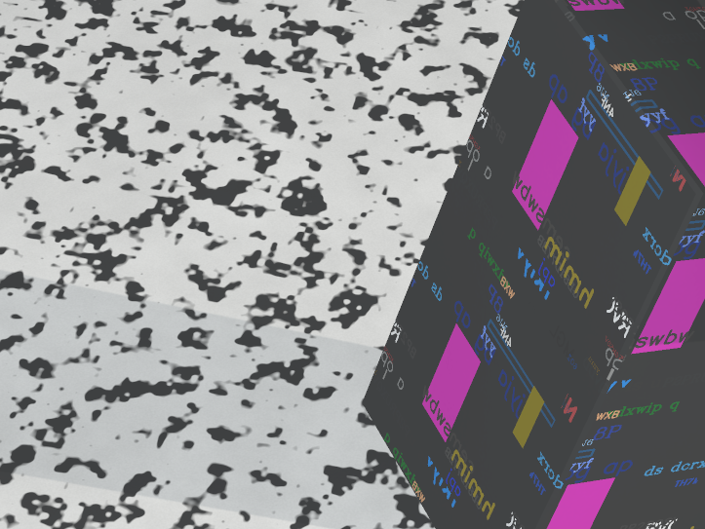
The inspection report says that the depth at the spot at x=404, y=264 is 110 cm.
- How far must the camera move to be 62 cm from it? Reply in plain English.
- That would be 48 cm.
